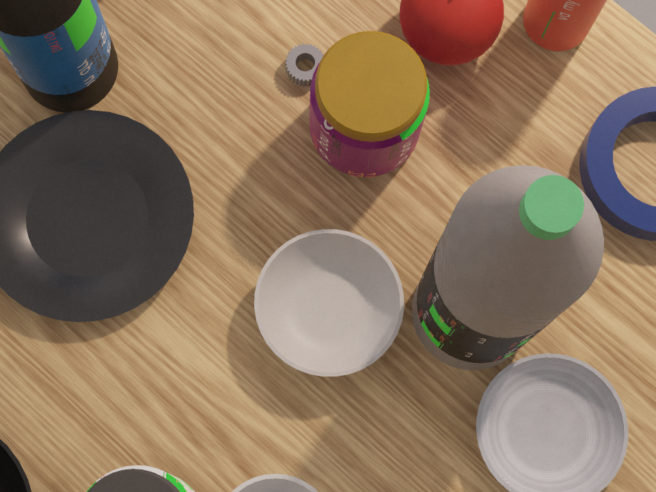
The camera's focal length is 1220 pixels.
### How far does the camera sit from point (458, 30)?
90.1 cm, roughly.

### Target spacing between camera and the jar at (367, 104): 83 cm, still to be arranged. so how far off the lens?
Depth: 85.3 cm.

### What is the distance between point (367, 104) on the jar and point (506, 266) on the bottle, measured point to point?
About 23.4 cm, straight-line.

